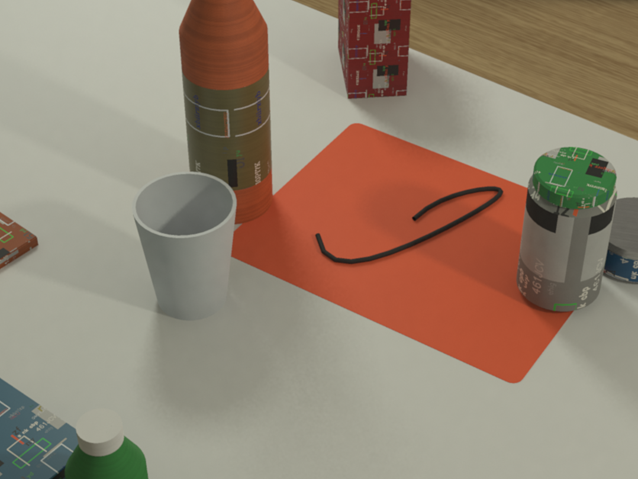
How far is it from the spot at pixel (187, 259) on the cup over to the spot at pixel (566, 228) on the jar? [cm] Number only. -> 30.8
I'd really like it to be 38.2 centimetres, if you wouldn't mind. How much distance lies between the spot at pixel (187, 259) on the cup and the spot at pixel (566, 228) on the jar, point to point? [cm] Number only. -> 30.8
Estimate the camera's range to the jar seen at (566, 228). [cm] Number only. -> 111
